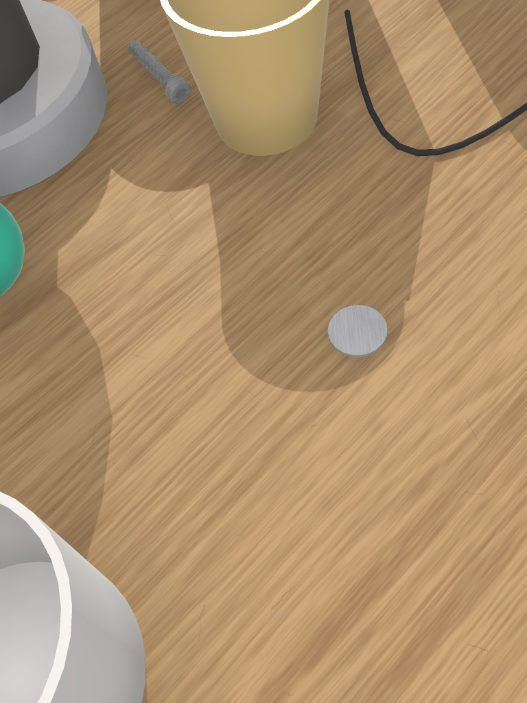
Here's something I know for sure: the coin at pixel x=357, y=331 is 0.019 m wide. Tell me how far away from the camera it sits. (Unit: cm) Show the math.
Real size ≈ 1.9 cm (as stated)
Opposite edges: (328, 330), (387, 330)
Size in pixels = 387 - 328 = 59 px
Focal length ≈ 790 px
Depth = focal length × real size / size in pixels = 790 × 1.9 / 59 = 25.4 cm
